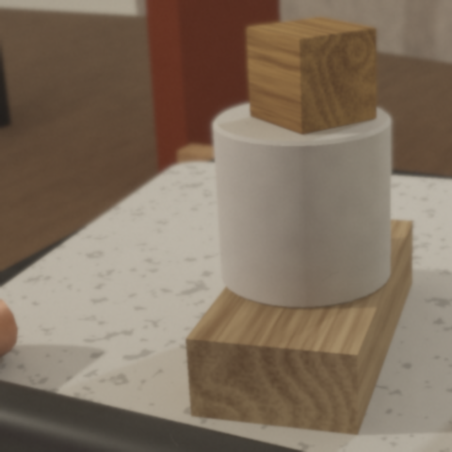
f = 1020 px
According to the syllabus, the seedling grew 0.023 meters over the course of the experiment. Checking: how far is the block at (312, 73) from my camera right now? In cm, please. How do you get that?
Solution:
Real span ≈ 4.4 cm
Endpoints: (249, 78), (376, 72)
Span in pixels = √((376 - 249)² + (78 - 72)²) = 127 px
Distance from the camera = focal length · real span / span in pixels = 1020 · 4.4 / 127 = 35.3 cm
